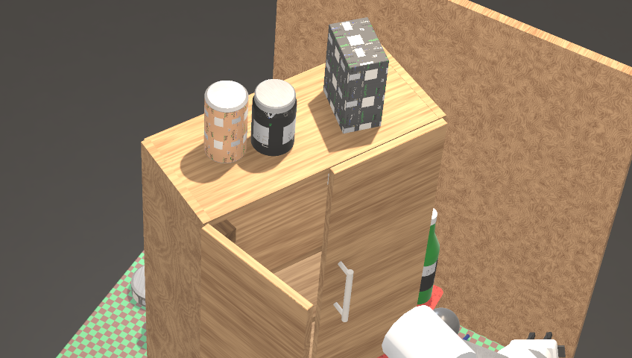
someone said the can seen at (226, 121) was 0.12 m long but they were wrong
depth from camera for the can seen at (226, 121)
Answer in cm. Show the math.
Real span ≈ 13.1 cm
Endpoints: (226, 80), (226, 162)
Span in pixels = 162 − 80 = 82 px
Focal length ≈ 1720 px
Distance = focal length × real span / span in pixels = 1720 × 13.1 / 82 = 274.8 cm
